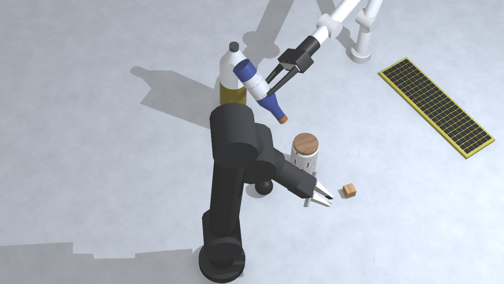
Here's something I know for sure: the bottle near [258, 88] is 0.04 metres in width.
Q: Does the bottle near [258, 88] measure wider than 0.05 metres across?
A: nope
